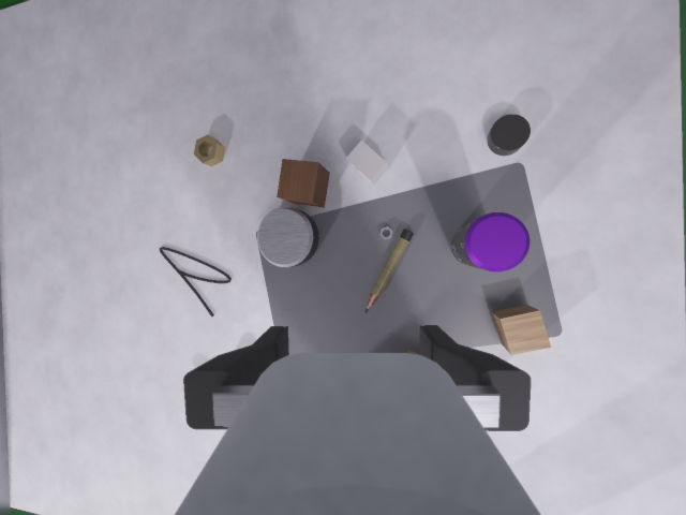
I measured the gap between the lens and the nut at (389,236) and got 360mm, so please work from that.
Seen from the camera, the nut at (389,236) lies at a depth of 360mm.
